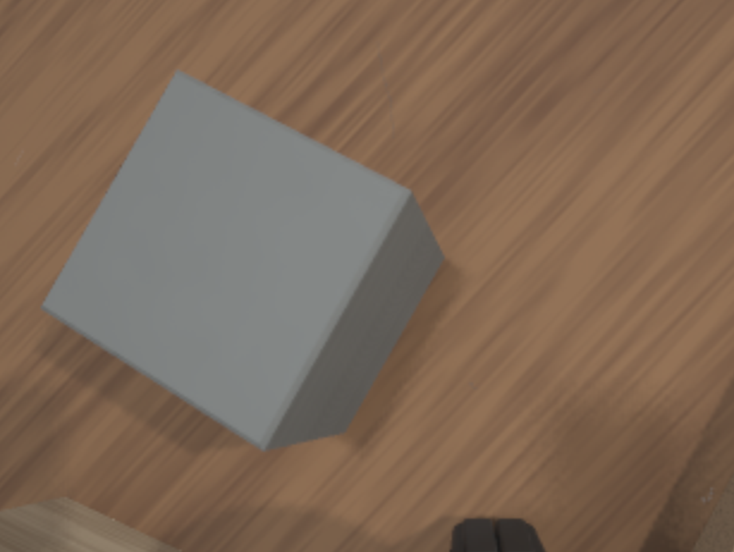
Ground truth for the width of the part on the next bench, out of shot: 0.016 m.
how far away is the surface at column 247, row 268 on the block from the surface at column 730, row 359 0.121 m.
